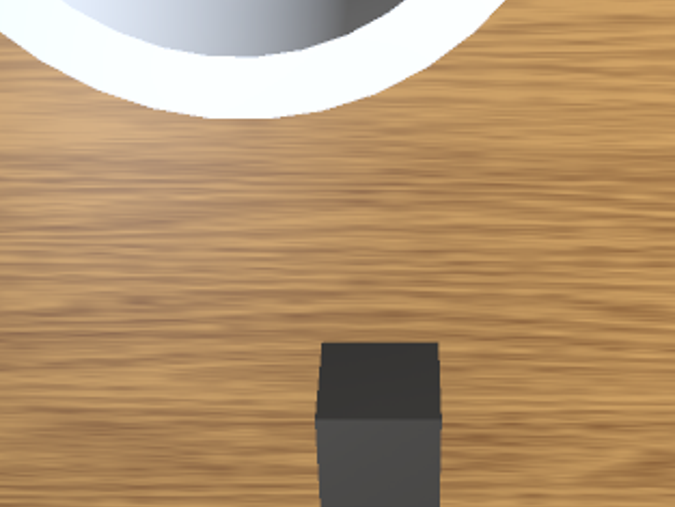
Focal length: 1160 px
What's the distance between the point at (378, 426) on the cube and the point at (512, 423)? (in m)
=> 0.04 m
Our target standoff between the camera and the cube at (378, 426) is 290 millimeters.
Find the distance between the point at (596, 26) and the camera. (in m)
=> 0.186 m
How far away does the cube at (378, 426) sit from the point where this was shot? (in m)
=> 0.204 m
